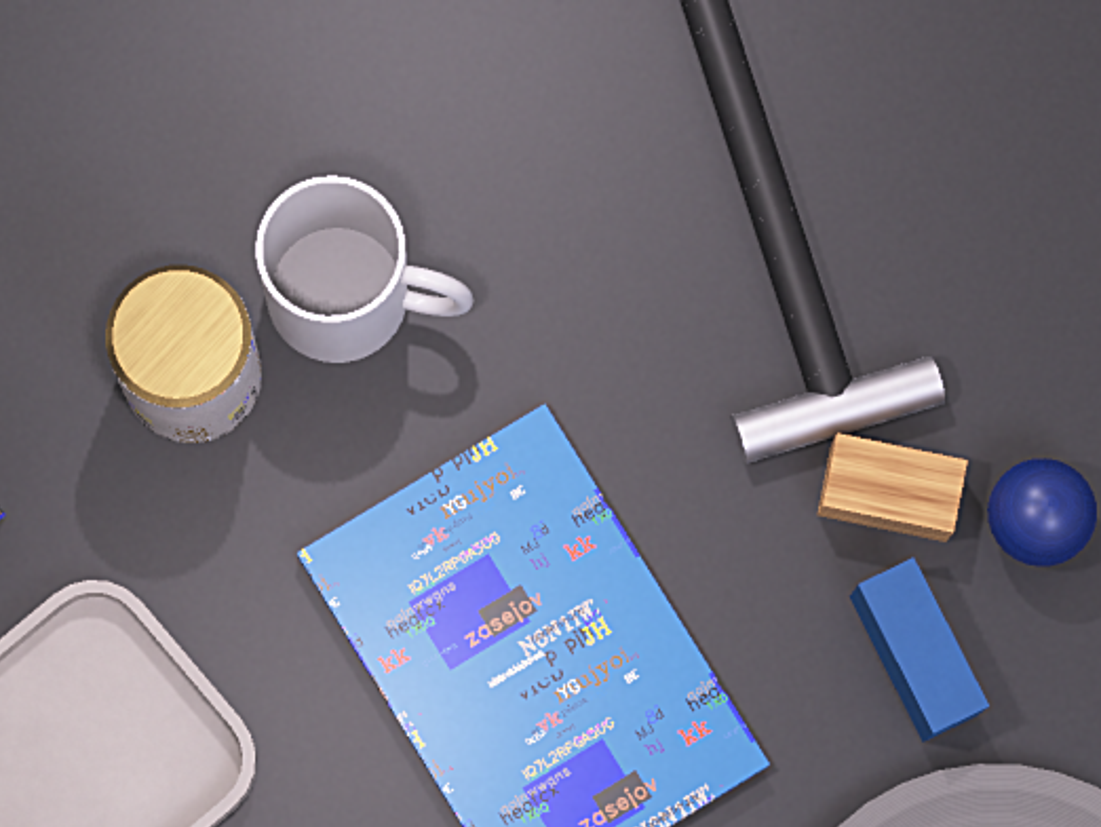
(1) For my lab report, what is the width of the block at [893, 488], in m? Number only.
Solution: 0.04
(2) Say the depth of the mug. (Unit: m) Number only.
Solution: 2.06
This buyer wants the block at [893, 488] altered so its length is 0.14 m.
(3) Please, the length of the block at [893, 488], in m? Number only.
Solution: 0.07
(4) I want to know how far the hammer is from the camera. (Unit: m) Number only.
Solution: 2.04
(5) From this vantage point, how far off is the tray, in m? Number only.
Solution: 2.02
